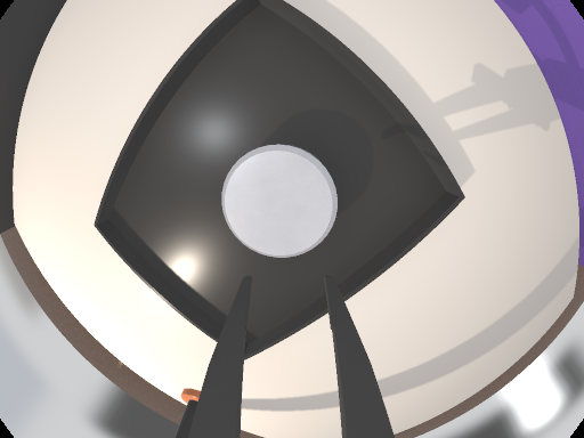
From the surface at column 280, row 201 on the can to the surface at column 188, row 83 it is 13.8 centimeters.
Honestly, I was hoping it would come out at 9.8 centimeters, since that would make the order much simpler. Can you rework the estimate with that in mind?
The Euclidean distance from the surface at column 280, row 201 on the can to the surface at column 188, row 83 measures 13.8 centimeters.
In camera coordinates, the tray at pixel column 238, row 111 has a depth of 16.4 centimeters.
